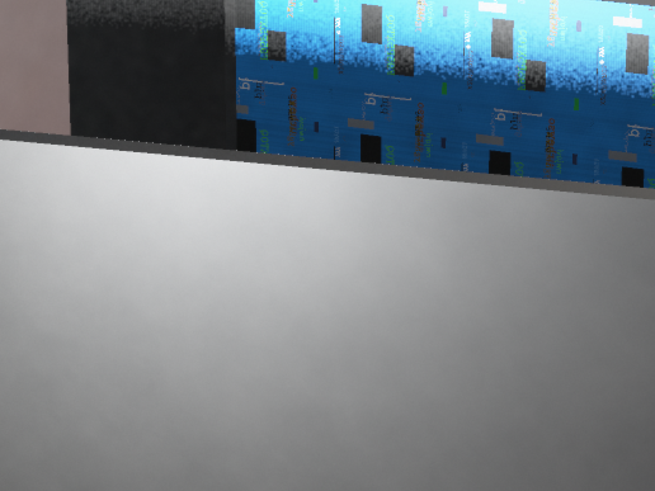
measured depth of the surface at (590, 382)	1.92 metres
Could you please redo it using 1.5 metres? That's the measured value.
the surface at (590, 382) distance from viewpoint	1.5 metres
